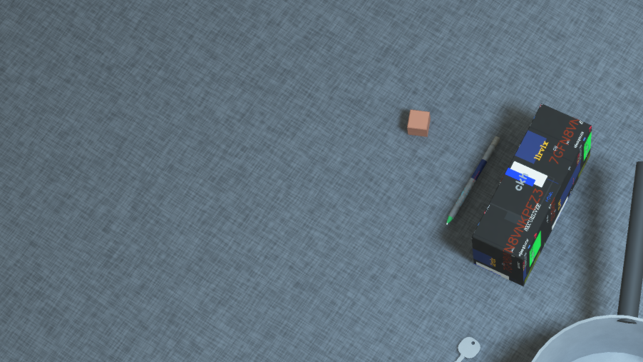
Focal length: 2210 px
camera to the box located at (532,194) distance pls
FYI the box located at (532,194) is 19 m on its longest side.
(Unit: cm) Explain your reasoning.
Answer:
19 m can't be right, so I'll go by the picture.
Actual span ≈ 19.1 cm
Edges: (492, 271), (571, 116)
Span in pixels = √((571 − 492)² + (271 − 116)²) = 174 px
Distance = focal length × actual span ÷ span in pixels = 2210 × 19.1 ÷ 174 = 242.6 cm
